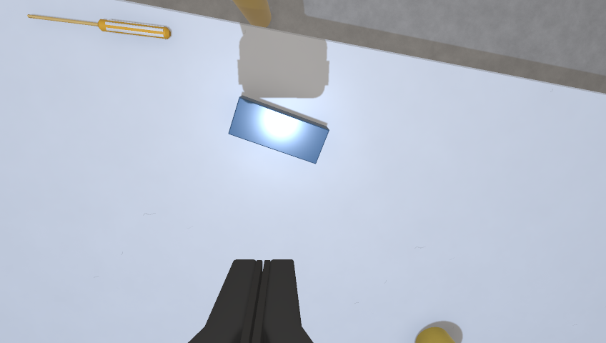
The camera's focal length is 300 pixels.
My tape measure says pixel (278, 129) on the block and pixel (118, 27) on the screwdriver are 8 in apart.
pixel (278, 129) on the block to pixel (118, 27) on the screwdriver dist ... 8 in
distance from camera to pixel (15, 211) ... 15.6 in
